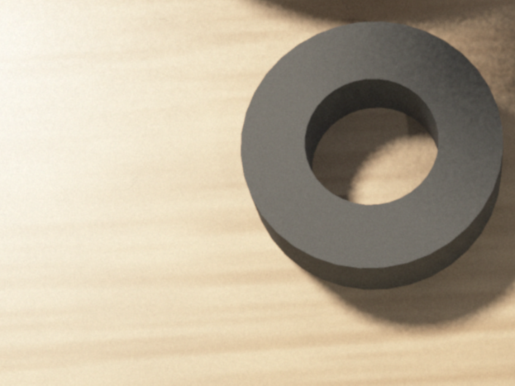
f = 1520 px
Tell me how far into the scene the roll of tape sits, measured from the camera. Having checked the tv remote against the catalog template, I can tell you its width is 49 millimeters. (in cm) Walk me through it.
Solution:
Real span ≈ 6.2 cm
Edge pixels: (241, 160), (502, 150)
Span in pixels = sqrt((502 - 241)^2 + (160 - 150)^2) = 261 px
Distance = focal length * real span / span in pixels = 1520 * 6.2 / 261 = 36.1 cm
